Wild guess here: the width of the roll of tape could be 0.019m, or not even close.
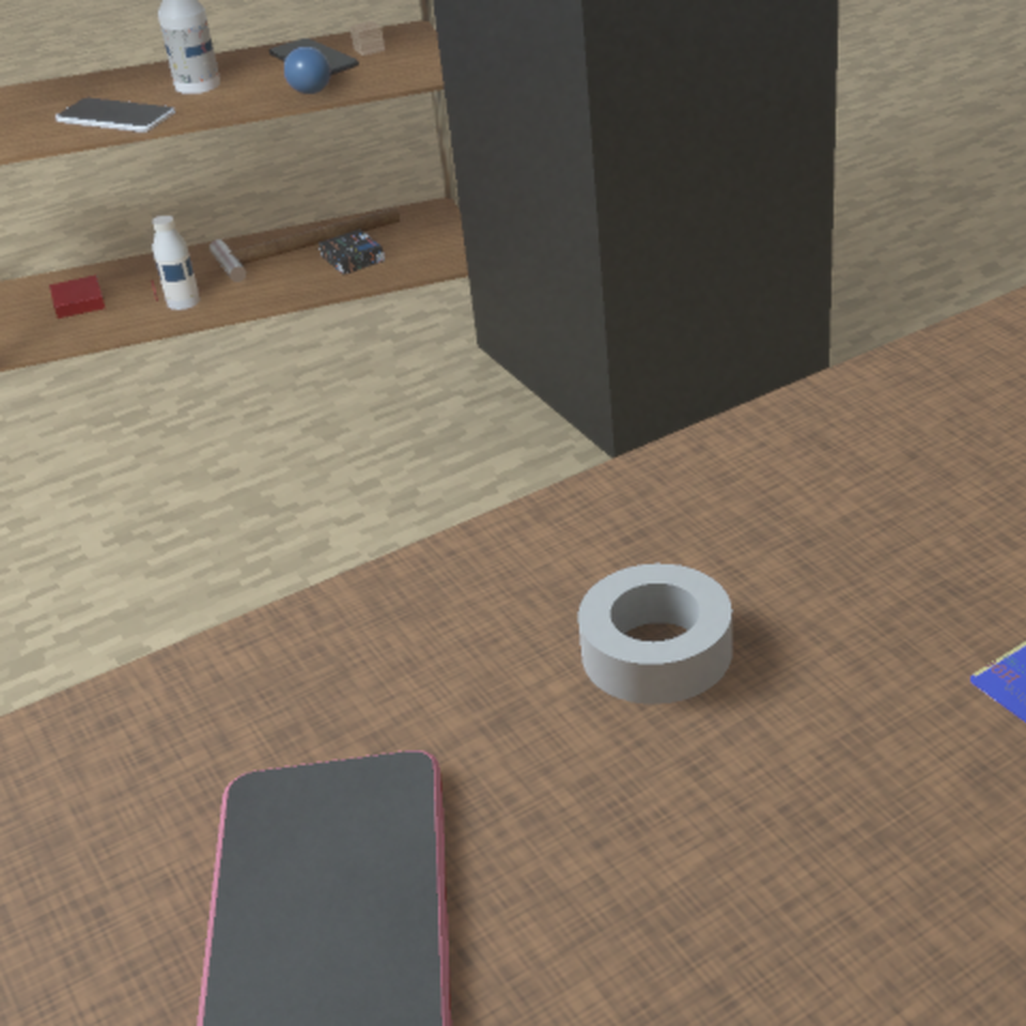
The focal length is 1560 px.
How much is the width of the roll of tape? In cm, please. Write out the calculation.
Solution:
Distance: about 54.8 cm
Edge pixels: (580, 633), (732, 633)
Size in the image = 732 - 580 = 152 px
True size = distance * size in the image / focal length = 54.8 * 152 / 1560 = 5.3 cm
